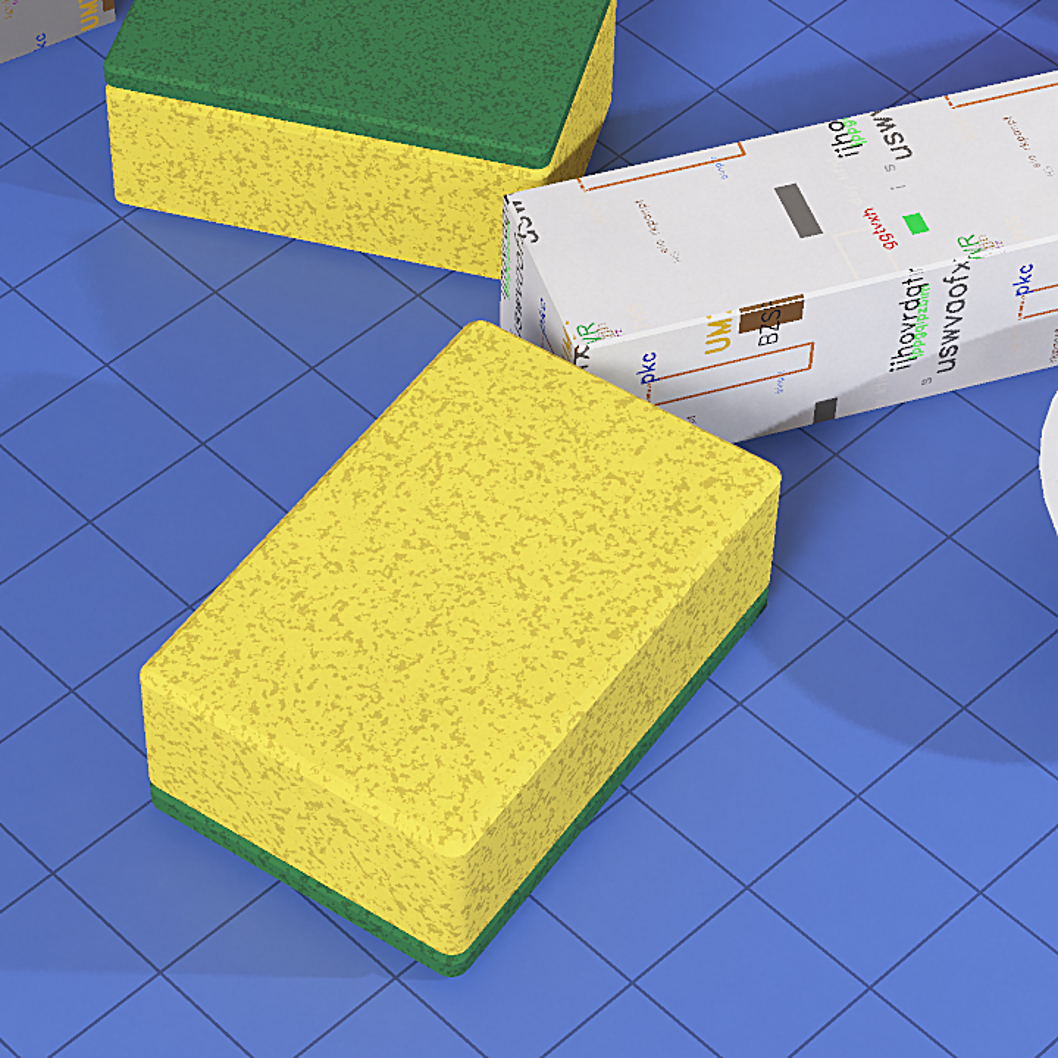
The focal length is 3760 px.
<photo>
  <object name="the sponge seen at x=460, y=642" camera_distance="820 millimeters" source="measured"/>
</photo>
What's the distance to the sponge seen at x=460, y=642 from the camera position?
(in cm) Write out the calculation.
Depth = 82.0 cm (as stated)
So the depth is 82.0 cm.
